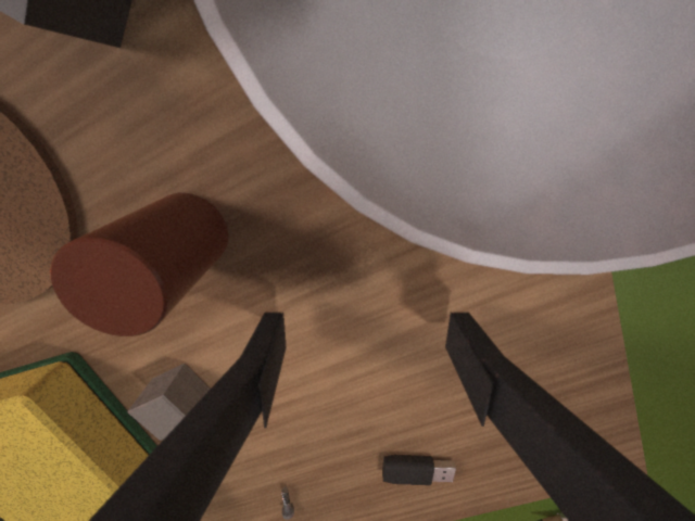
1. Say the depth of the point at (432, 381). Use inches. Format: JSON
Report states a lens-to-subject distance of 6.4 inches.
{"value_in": 6.4}
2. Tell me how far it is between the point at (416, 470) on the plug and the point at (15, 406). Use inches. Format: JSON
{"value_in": 7.3}
